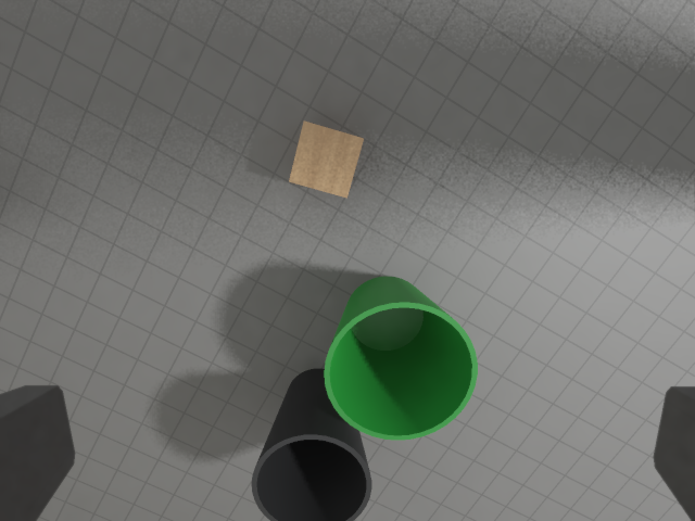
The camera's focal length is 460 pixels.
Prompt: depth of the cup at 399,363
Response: 32 cm

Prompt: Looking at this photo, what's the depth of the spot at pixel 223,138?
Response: 30 cm

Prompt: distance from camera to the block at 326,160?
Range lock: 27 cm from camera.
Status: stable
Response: 27 cm

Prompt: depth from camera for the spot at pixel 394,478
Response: 37 cm

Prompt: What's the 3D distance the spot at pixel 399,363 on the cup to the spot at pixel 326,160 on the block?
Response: 15 cm

